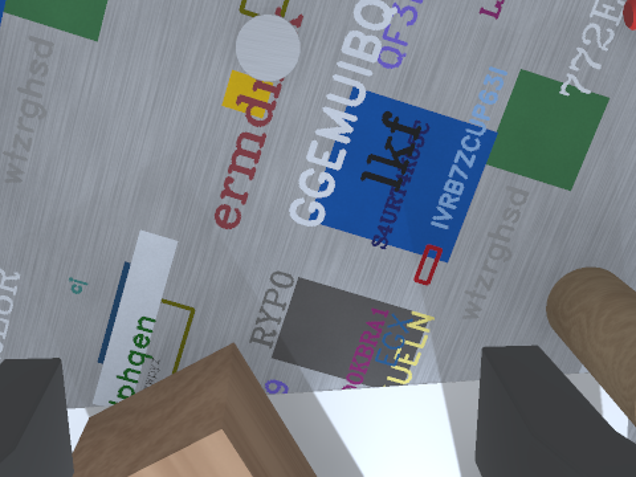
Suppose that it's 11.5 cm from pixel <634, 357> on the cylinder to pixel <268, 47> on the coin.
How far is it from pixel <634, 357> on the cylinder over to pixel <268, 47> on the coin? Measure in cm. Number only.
11.5
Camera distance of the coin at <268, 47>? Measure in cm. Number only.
21
